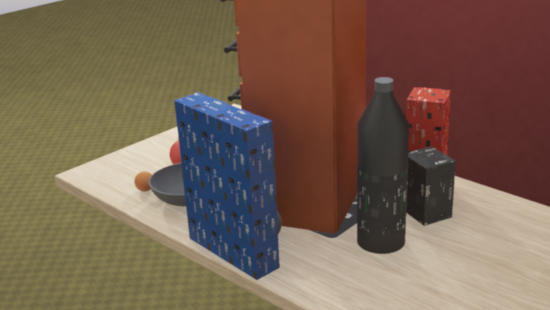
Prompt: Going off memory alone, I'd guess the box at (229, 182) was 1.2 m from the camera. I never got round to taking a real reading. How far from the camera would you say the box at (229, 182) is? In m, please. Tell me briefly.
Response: 1.26 m or so.

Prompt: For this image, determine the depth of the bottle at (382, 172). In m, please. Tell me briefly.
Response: Depth: 1.28 m.

